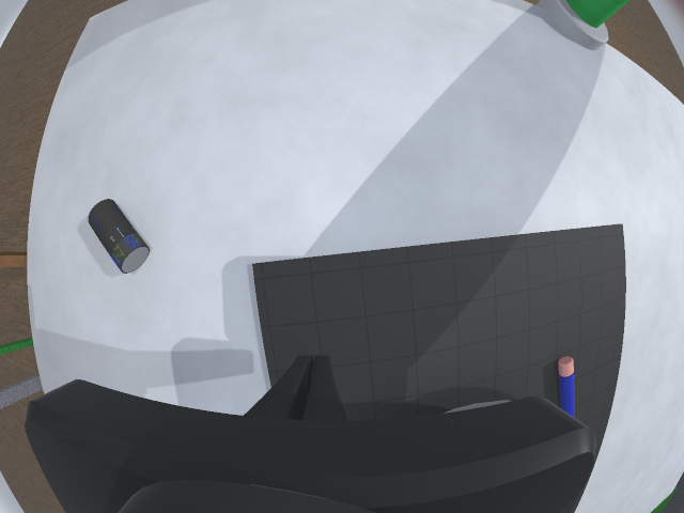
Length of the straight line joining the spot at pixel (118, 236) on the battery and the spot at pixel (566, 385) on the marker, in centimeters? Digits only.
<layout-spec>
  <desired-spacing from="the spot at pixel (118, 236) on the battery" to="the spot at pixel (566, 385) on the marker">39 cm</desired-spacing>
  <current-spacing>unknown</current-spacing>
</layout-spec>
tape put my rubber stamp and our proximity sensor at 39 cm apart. 34.3
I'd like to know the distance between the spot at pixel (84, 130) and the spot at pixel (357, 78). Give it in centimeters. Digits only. 24.2
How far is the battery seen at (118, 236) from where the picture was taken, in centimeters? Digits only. 14.9
